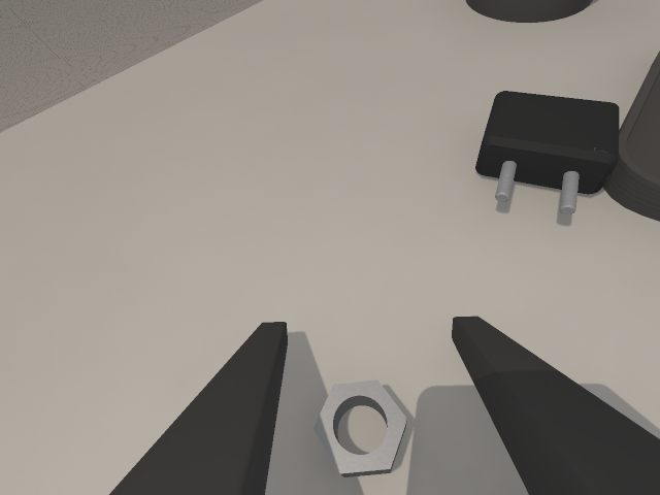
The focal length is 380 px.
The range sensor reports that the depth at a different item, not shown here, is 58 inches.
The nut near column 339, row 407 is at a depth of 4 inches.
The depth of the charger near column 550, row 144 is 5 inches.
